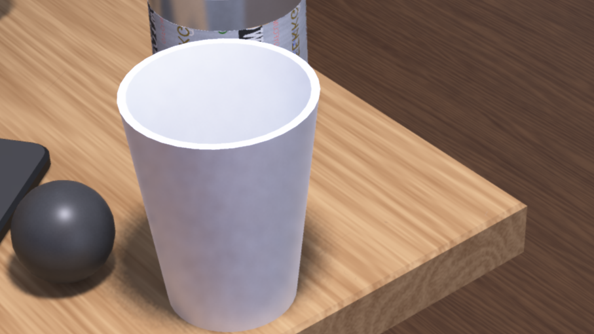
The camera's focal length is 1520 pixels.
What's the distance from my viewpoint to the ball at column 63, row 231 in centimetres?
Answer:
60.9 centimeters.
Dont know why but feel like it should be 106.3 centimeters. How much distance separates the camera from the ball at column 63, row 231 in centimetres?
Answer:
60.9 centimeters.
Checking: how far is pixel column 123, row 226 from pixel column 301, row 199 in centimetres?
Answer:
11.3 centimeters.
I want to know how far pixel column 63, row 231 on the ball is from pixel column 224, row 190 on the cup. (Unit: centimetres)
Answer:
8.7 centimeters.
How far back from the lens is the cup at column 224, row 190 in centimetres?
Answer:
55.6 centimeters.
